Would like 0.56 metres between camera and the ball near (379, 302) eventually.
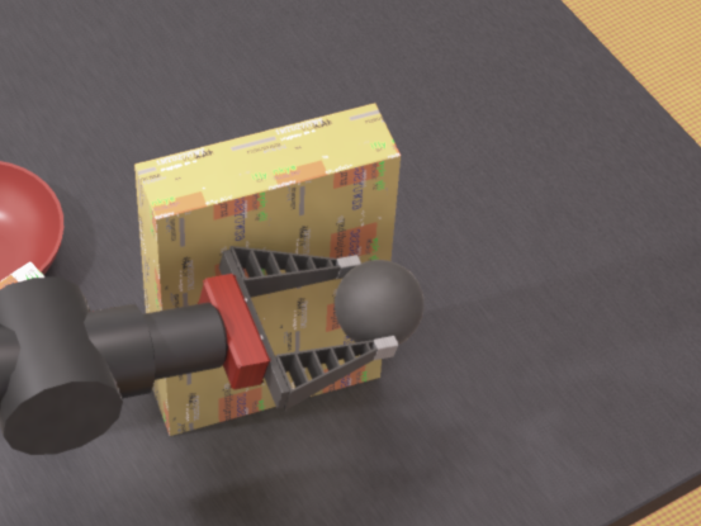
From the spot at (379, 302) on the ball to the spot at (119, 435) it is 0.32 metres.
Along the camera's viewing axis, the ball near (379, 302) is 1.48 metres out.
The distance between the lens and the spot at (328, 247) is 1.56 metres.
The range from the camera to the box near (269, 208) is 1.49 metres.
